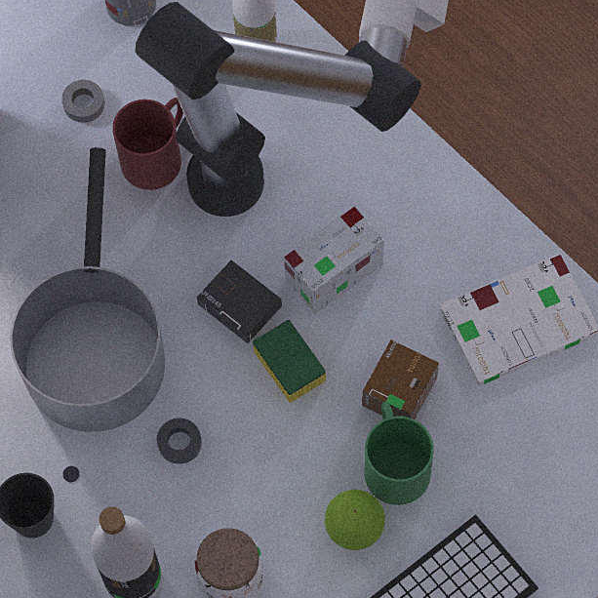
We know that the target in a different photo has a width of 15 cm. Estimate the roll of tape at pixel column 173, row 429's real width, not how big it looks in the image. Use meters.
0.06 m
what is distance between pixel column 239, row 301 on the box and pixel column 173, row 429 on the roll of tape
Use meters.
0.2 m
